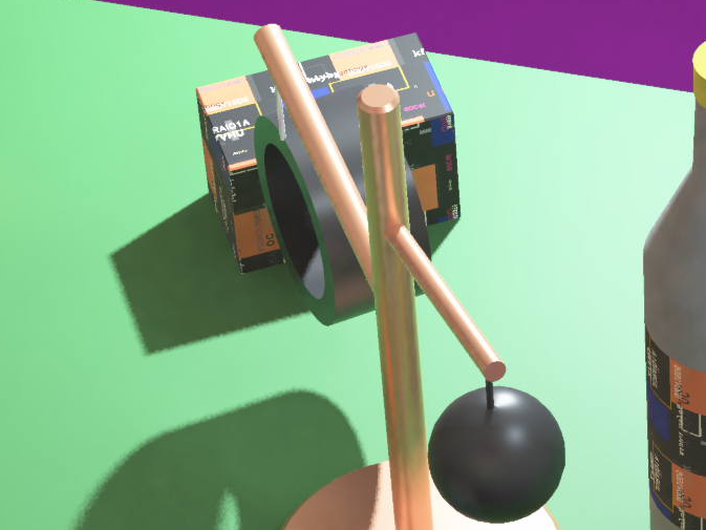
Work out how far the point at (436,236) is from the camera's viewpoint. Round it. 2.2 m
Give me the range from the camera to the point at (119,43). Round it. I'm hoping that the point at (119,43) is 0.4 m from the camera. 2.3 m
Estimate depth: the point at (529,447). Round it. 1.8 m
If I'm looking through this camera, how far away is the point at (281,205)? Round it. 2.1 m
